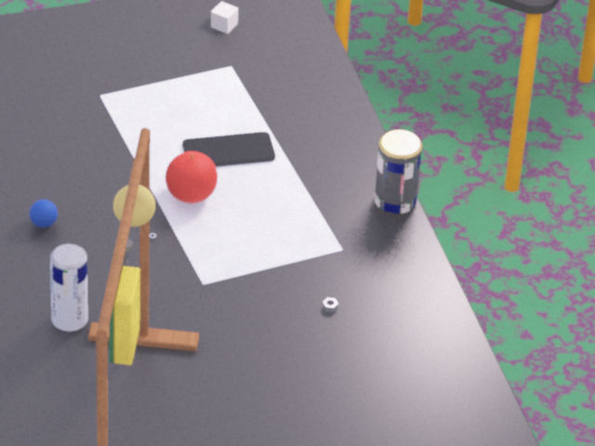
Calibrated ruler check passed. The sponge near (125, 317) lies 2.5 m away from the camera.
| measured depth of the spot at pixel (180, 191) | 3 m |
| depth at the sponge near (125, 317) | 2.5 m |
